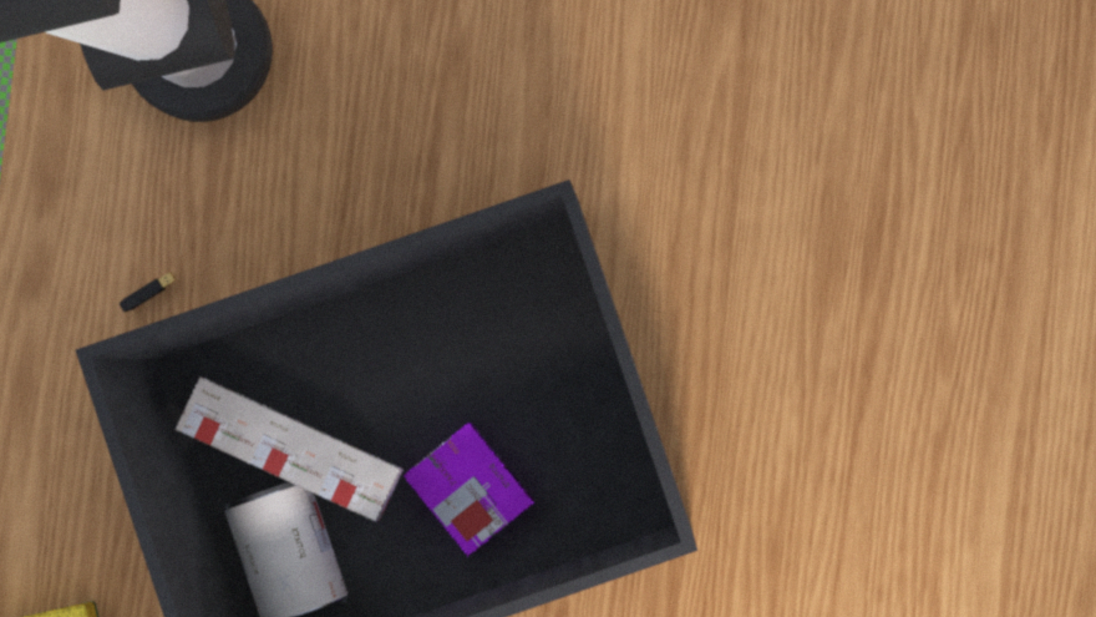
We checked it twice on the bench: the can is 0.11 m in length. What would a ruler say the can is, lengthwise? Based on your figure, 0.11 m.
